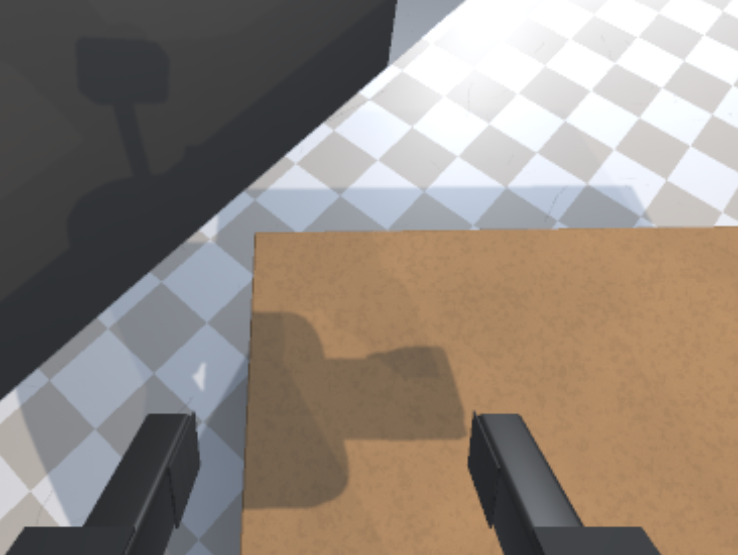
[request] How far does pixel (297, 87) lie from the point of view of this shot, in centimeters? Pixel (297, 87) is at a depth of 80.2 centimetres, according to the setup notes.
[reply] 80.2 centimetres
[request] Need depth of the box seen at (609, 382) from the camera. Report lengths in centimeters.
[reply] ~19.8 centimetres
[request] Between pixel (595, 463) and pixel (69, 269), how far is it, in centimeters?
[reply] ~64.8 centimetres
